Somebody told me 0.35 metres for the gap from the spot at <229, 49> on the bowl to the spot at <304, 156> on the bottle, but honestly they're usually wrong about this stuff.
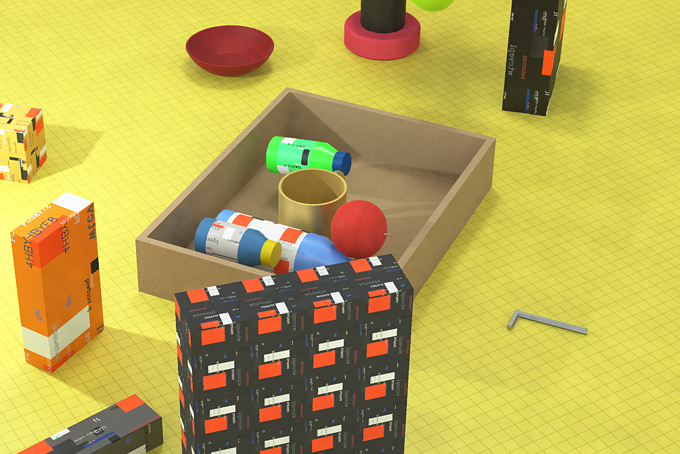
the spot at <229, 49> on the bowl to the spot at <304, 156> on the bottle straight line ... 0.43 metres
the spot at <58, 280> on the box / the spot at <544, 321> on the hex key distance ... 0.56 metres
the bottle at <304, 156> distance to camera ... 1.96 metres
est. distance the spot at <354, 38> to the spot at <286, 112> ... 0.27 metres
